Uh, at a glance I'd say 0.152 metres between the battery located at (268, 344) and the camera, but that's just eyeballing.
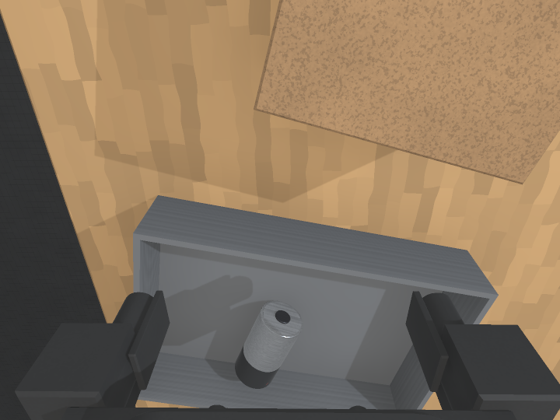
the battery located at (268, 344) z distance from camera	0.202 metres
